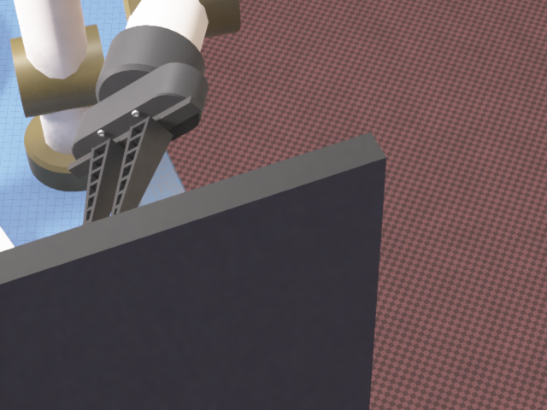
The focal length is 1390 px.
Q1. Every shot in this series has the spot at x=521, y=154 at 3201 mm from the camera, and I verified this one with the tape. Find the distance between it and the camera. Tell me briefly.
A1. The depth is 3201 mm.

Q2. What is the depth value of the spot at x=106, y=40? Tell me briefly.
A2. The camera is 1816 mm from the spot at x=106, y=40.

